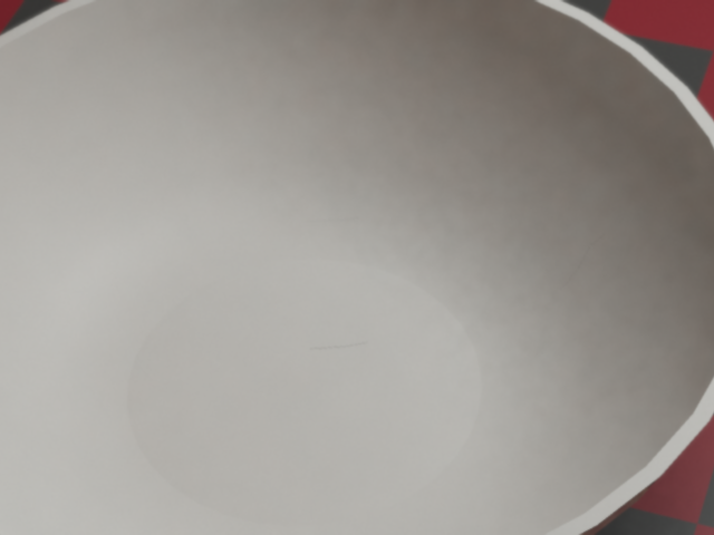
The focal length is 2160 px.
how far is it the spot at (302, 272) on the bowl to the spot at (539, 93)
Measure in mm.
62 millimeters

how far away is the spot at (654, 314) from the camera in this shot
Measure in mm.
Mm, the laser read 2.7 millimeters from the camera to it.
It looks closer to 418 millimeters, so I'd double-check that 2.7 millimeters.

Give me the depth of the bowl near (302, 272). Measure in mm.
455 millimeters

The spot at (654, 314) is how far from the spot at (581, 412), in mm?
24 millimeters

